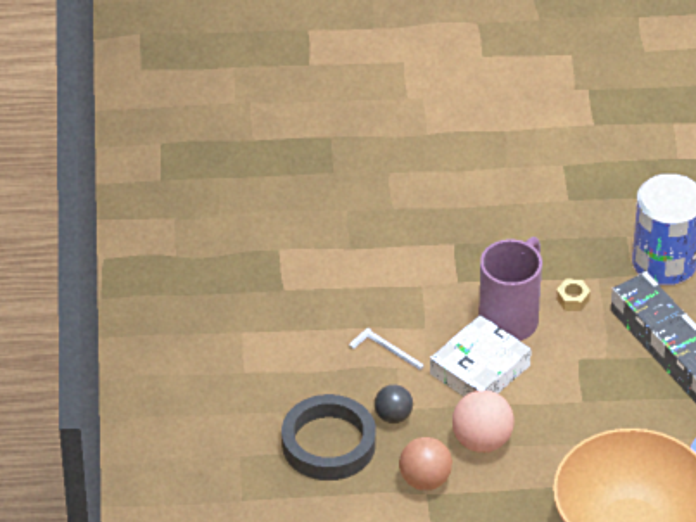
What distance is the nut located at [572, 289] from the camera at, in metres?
4.16 m
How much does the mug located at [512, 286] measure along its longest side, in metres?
0.1 m
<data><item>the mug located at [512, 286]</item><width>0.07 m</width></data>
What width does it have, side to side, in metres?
0.07 m
